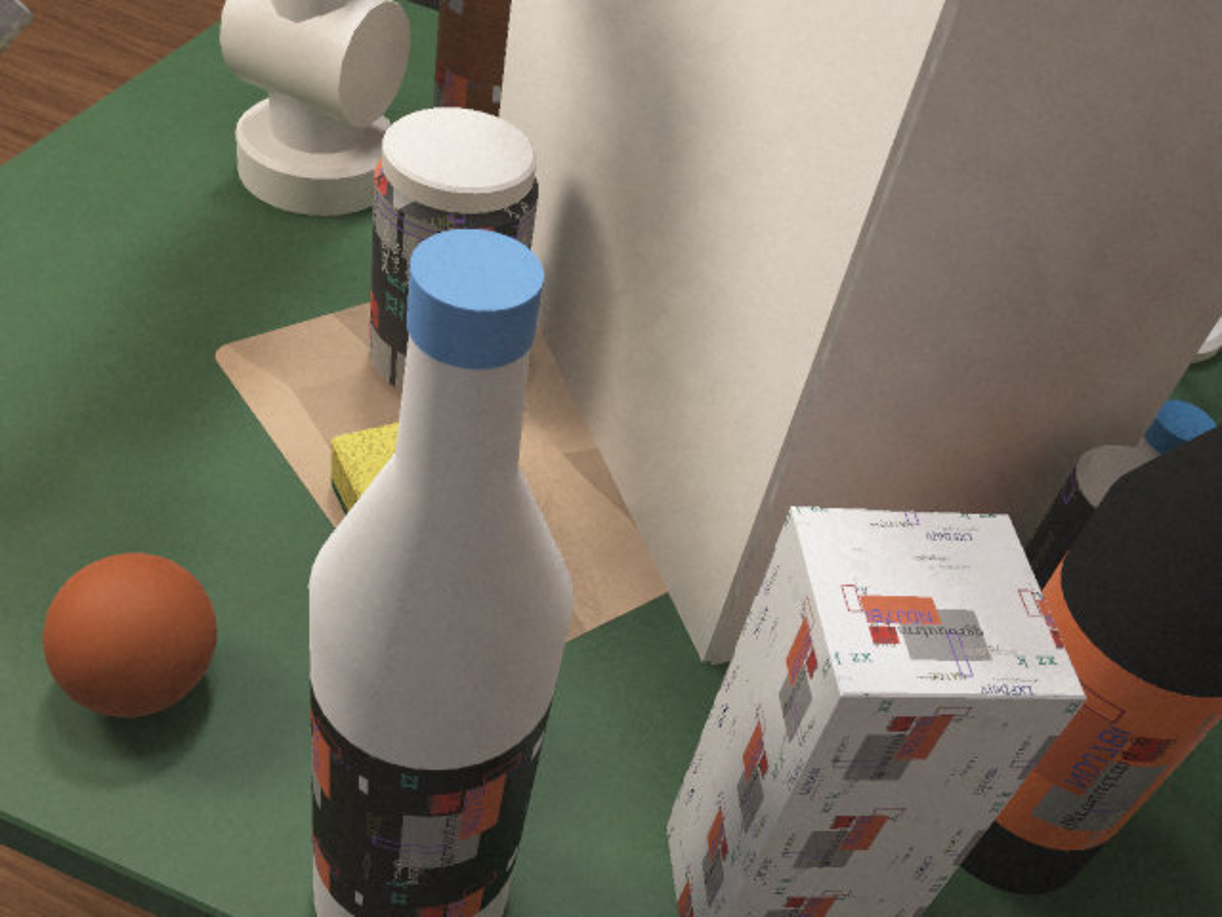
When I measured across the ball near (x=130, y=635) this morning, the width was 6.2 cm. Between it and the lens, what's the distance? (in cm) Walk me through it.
Physical size ≈ 6.2 cm, as given
Opposite edges: (69, 695), (190, 574)
Size in the image = √((190 − 69)² + (695 − 574)²) = 171 px
Focal length ≈ 1230 px
Distance from the camera = focal length × physical size / size in the image = 1230 × 6.2 / 171 = 44.6 cm
